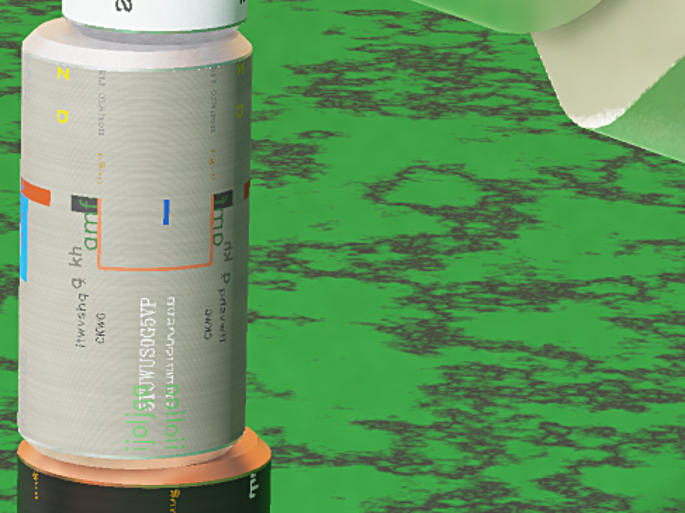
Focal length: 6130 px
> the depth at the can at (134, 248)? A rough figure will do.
174 cm
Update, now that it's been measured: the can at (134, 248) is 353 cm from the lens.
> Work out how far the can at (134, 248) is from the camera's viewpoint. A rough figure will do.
353 cm
